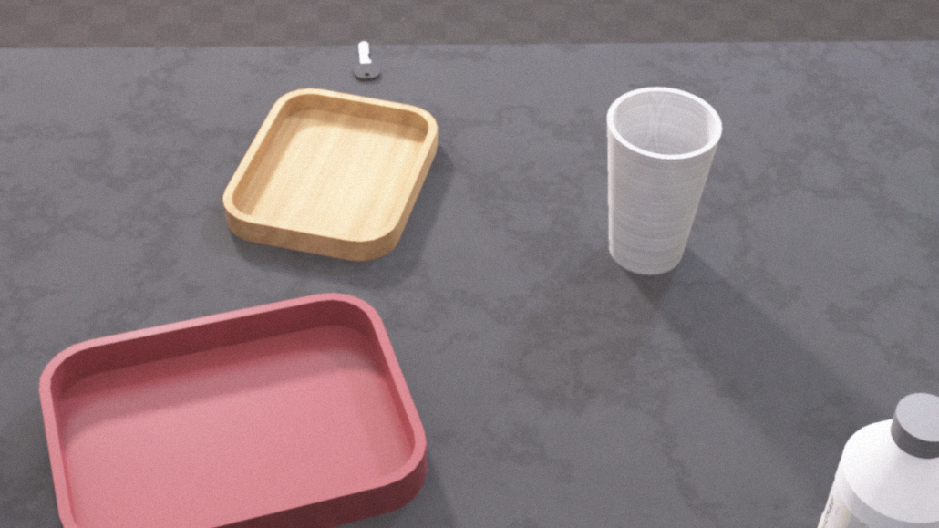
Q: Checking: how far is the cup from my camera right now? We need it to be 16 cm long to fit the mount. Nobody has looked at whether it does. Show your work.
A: Real size ≈ 11.7 cm
Endpoints: (664, 88), (664, 272)
Size in pixels = 272 − 88 = 184 px
Focal length ≈ 1390 px
Depth = focal length × real size ÷ size in pixels = 1390 × 11.7 ÷ 184 = 88.4 cm
